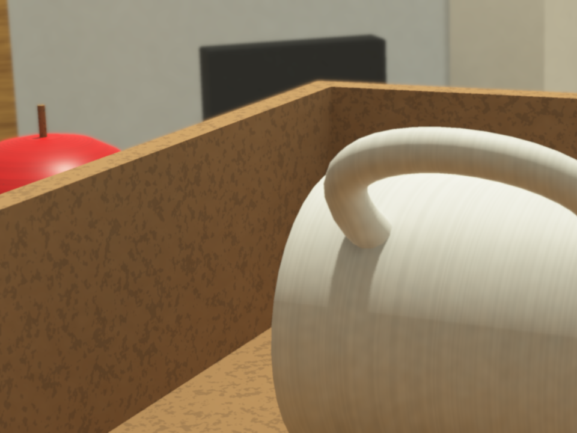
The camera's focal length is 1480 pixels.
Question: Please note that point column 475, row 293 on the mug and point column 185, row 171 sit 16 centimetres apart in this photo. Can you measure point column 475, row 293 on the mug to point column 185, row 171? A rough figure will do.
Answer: 16 centimetres

